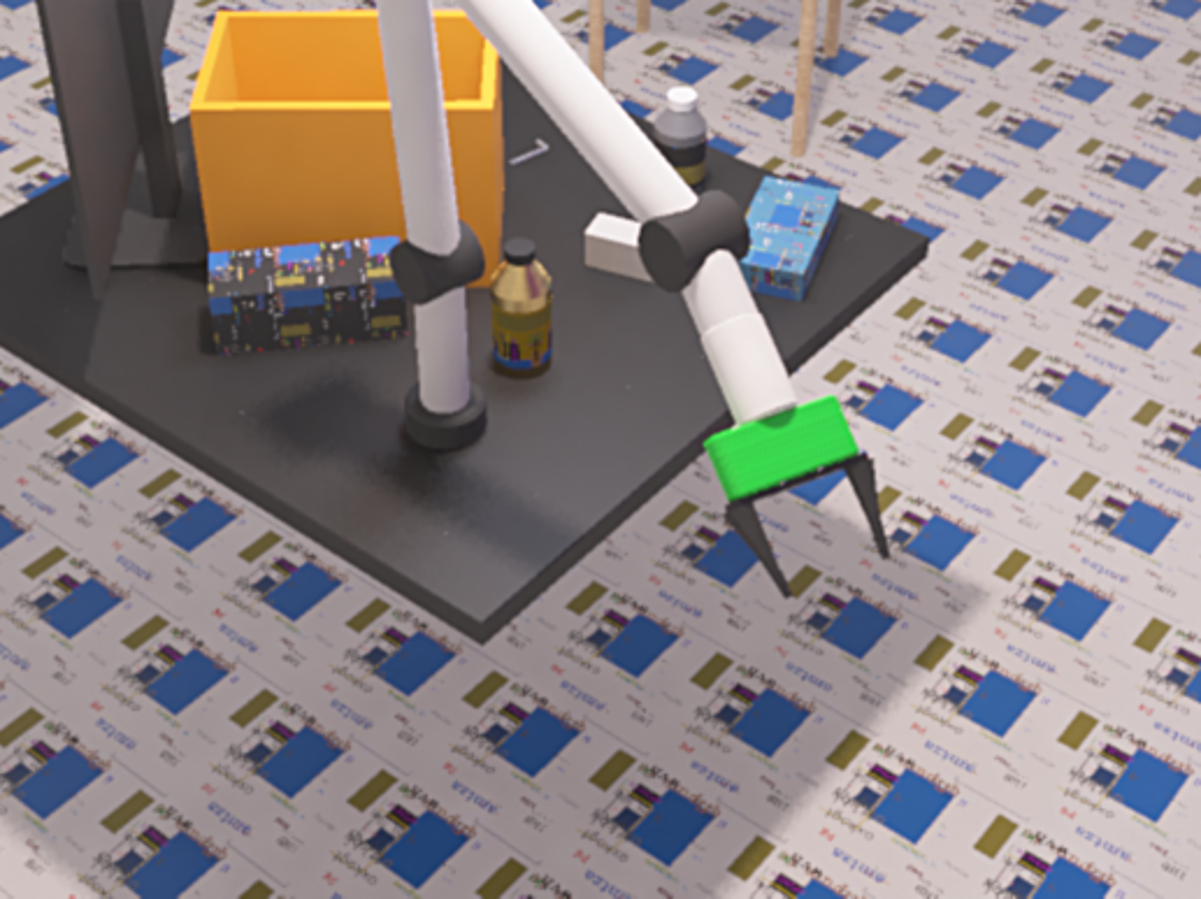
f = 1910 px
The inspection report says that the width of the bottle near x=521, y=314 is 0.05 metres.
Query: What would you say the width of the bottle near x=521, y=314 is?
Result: 0.05 metres
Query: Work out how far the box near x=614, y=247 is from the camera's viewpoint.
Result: Around 1.79 metres
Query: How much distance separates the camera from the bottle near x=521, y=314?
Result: Around 1.64 metres
